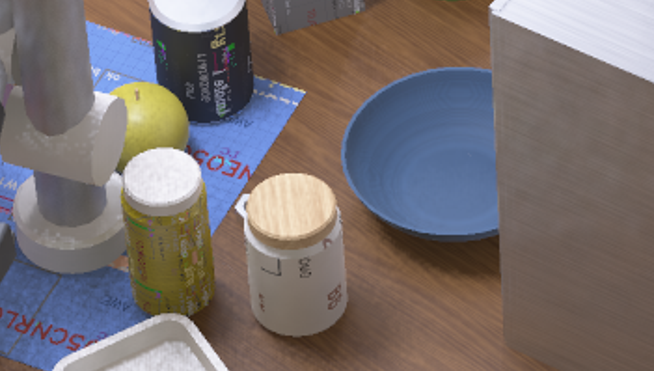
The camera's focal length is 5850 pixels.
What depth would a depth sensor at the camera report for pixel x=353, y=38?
4.55 m
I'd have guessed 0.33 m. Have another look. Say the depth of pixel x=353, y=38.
4.55 m
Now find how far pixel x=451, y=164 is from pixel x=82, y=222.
0.29 m
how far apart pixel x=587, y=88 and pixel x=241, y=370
0.41 m
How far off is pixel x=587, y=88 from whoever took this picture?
4.06 m
